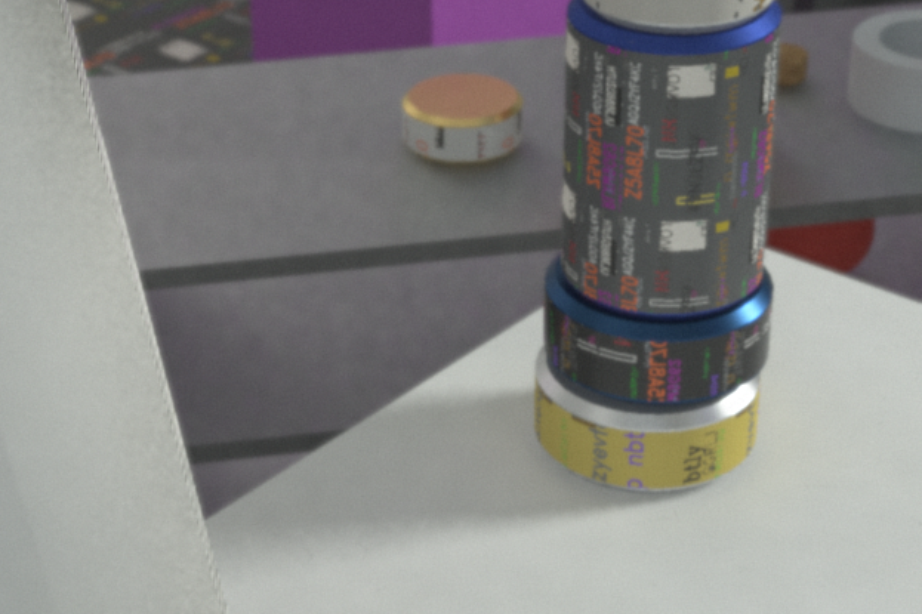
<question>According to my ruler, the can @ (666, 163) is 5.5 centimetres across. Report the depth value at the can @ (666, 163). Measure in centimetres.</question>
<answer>That's 55.1 centimetres.</answer>
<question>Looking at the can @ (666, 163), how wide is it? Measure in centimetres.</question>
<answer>5.5 centimetres, as you mentioned.</answer>
